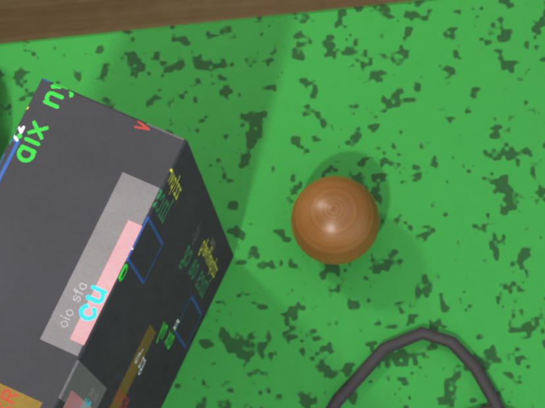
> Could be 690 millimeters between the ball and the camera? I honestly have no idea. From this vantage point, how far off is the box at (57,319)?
706 millimeters.
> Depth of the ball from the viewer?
869 millimeters.
